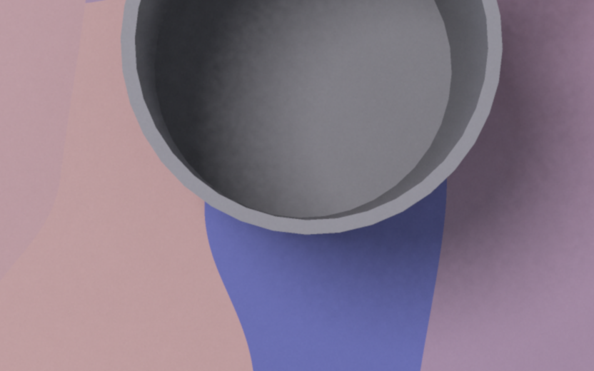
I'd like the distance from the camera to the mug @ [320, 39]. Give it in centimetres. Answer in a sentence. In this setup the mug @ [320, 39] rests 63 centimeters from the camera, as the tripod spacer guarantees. The distance from the camera to the mug @ [320, 39] is 63 centimeters.
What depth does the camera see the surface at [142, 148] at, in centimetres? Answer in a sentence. The distance between the lens and the surface at [142, 148] is 63 centimeters.
